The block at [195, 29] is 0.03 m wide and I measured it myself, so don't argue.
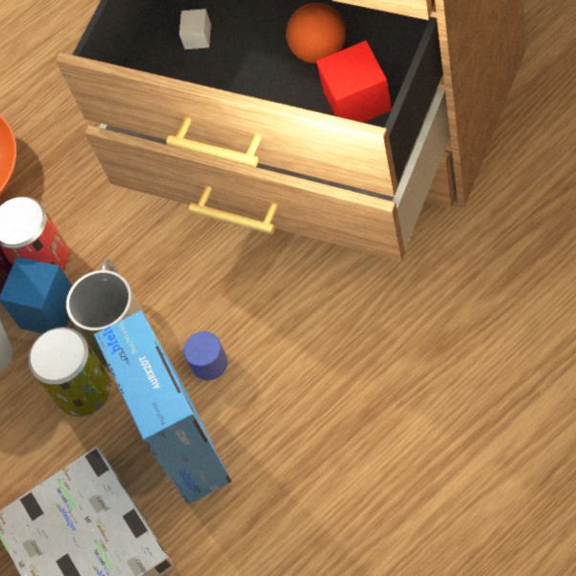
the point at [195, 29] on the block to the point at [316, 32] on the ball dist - 0.14 m
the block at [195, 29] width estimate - 0.03 m
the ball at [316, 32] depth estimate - 1.37 m
